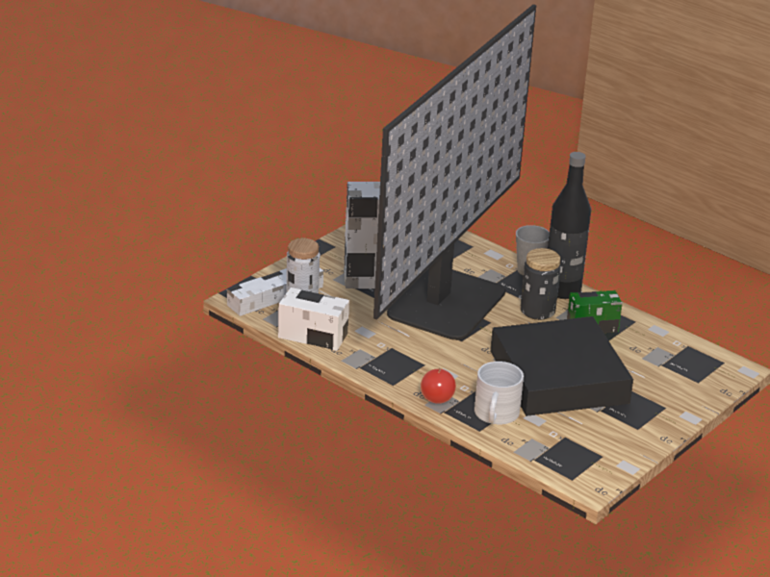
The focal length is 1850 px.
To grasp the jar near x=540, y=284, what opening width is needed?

0.07 m.

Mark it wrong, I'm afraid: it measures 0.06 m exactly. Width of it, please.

0.06 m.

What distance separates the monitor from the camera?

3.12 m.

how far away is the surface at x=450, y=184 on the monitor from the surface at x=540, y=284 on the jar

0.25 m.

